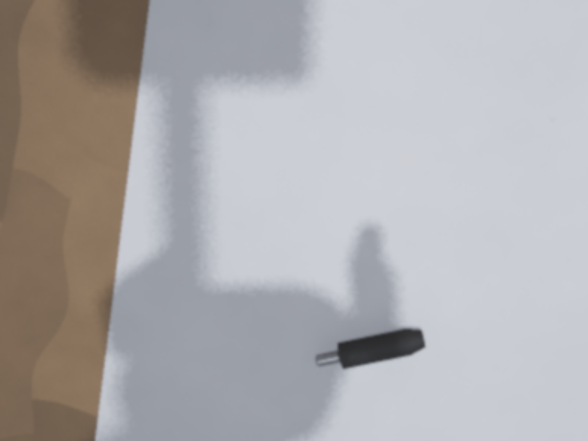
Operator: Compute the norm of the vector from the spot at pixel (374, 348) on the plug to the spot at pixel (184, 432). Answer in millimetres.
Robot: 102
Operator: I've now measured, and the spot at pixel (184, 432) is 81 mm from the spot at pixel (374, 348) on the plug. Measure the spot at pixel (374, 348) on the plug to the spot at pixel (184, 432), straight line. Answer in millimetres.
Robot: 81
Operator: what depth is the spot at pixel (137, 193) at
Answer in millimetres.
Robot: 285
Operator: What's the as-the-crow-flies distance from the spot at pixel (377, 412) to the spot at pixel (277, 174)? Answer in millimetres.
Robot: 96
